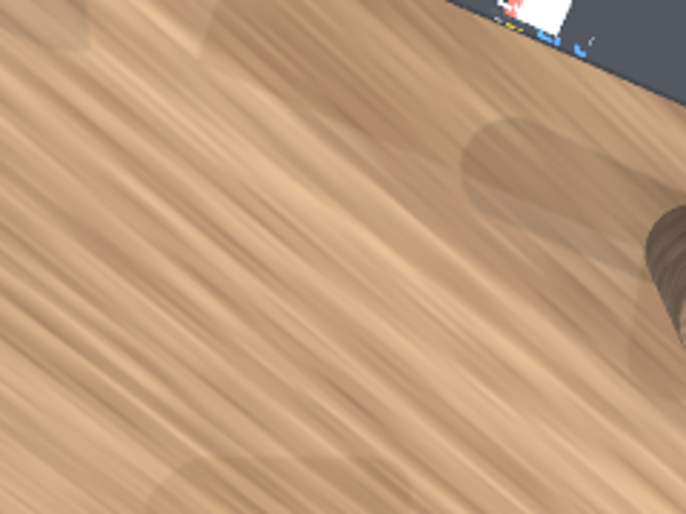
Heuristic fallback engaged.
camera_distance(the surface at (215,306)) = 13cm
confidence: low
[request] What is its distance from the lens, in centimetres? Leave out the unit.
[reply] 31.7
